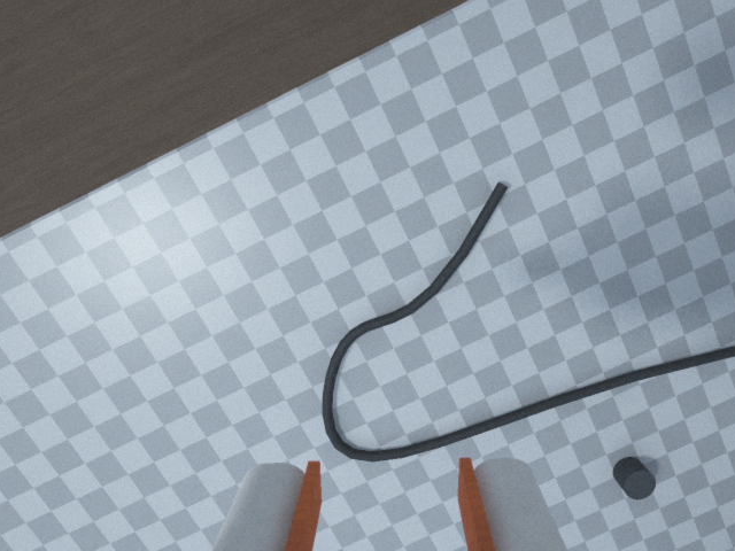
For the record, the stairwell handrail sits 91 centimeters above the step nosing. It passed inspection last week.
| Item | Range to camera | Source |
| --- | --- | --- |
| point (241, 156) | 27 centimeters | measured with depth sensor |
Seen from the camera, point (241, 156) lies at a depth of 27 centimeters.
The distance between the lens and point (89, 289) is 29 centimeters.
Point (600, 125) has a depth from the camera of 26 centimeters.
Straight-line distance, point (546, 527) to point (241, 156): 24 centimeters.
